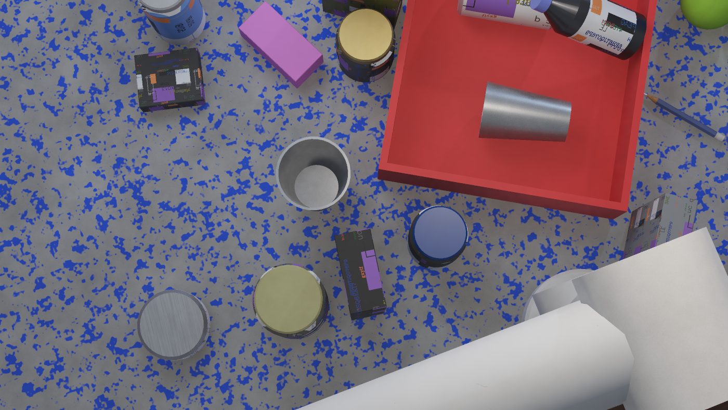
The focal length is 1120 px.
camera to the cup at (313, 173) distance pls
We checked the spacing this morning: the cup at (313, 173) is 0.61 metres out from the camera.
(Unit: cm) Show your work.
Distance from the camera ≈ 61.0 cm (as stated)
There's nothing to calculate: the depth is 61.0 cm.
